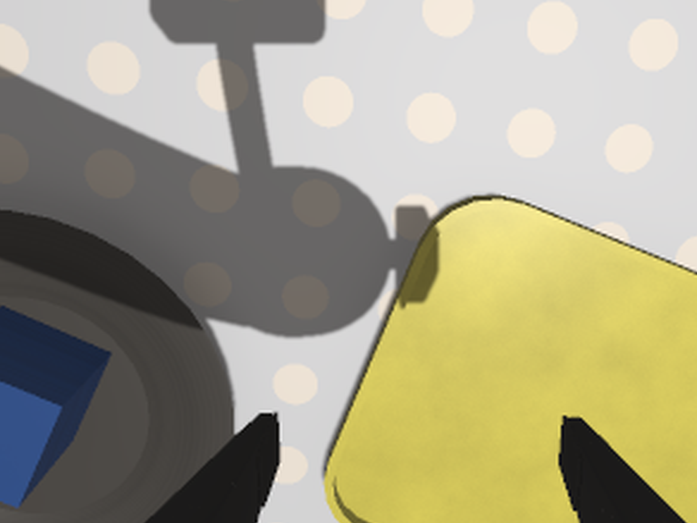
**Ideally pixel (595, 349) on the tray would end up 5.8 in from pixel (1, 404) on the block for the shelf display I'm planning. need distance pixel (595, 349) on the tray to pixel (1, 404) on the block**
~10.5 in.

